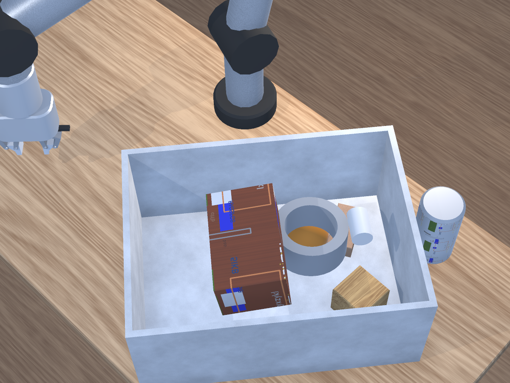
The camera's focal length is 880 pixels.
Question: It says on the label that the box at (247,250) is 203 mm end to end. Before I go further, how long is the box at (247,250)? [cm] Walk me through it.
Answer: Actual size = 20.3 cm, as given
So the length is 20.3 cm.
